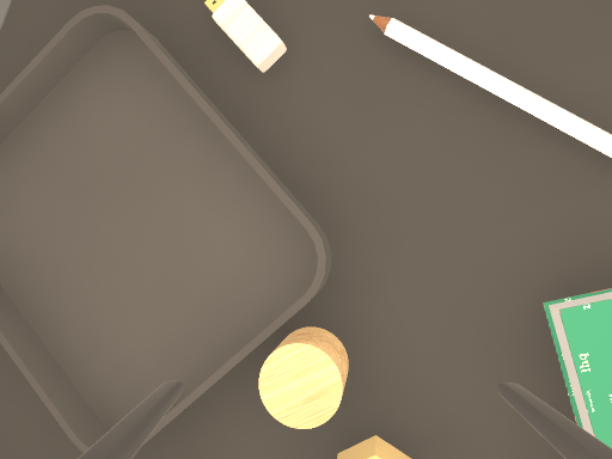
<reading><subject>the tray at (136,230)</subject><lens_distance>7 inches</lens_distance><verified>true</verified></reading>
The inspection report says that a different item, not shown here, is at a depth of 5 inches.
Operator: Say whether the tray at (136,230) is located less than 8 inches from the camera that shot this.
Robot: yes
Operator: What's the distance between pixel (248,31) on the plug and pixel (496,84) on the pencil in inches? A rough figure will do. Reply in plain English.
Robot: The straight-line distance between pixel (248,31) on the plug and pixel (496,84) on the pencil is 4 inches.
